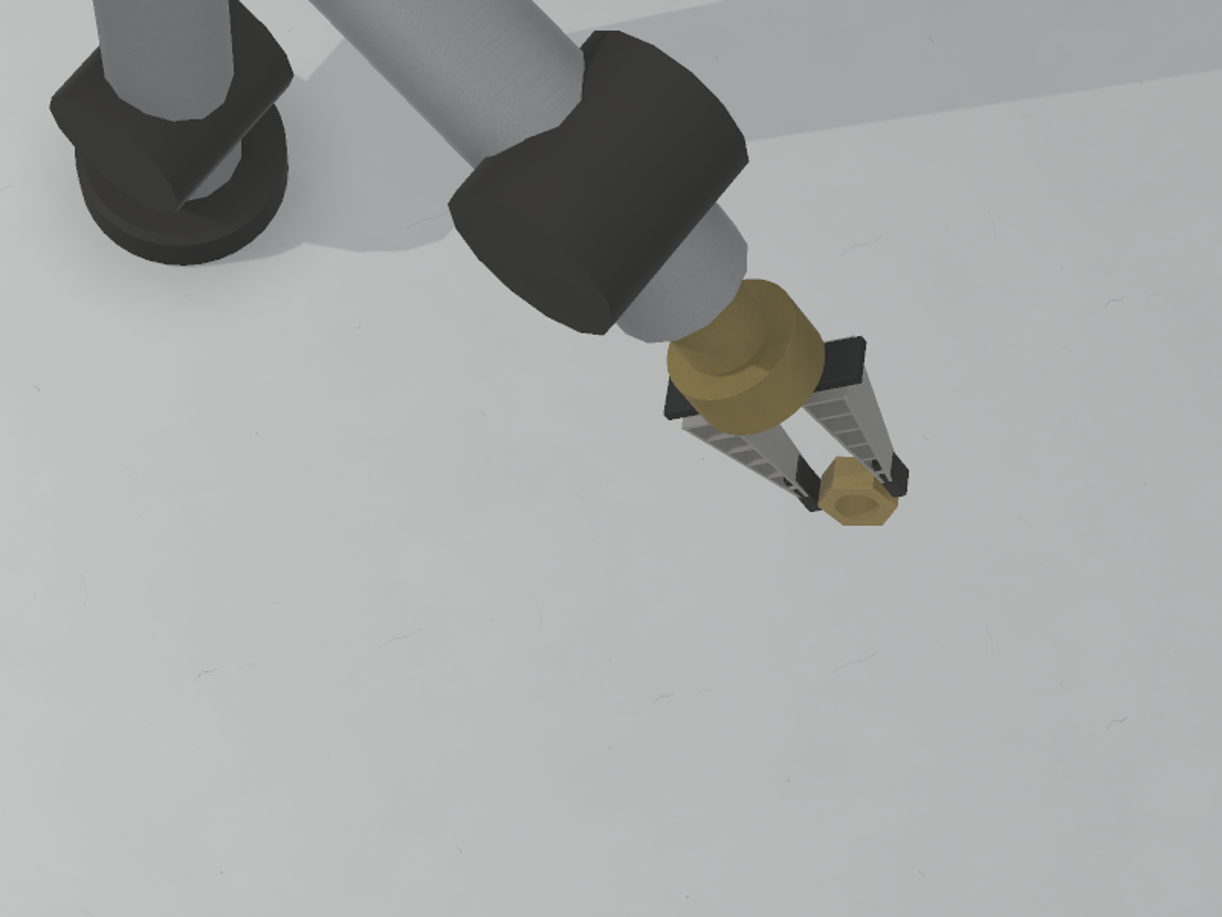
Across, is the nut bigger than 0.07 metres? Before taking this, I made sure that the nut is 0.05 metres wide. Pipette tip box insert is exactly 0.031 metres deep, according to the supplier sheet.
no
